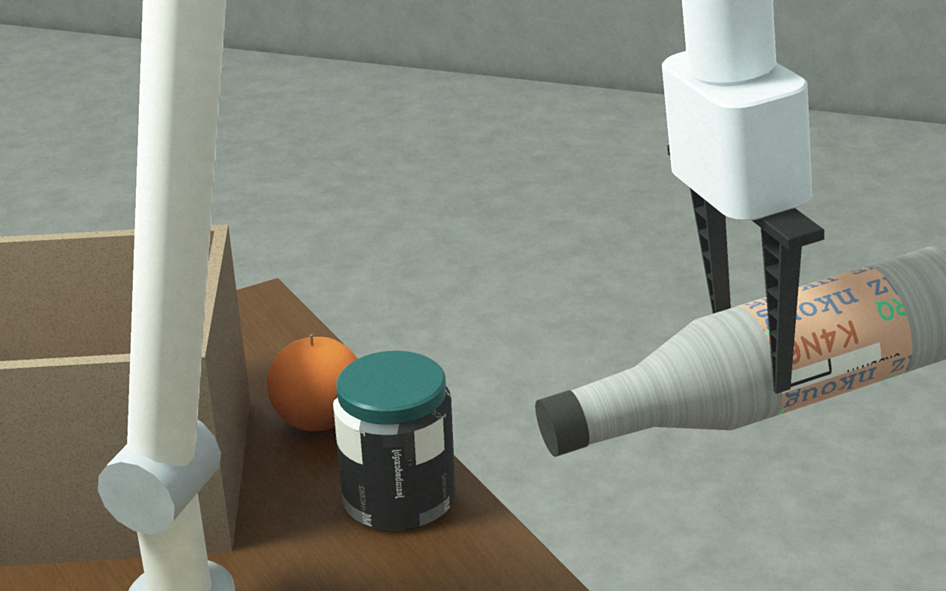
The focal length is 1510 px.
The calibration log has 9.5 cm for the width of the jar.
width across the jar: 9.5 cm
